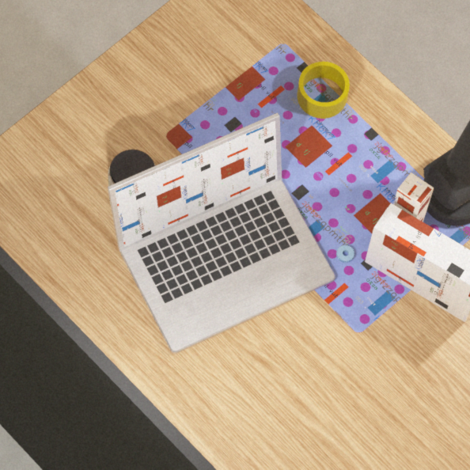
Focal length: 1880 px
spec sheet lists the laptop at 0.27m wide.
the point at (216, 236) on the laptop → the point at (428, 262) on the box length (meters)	0.33
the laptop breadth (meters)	0.27
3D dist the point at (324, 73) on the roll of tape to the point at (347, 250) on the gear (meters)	0.3
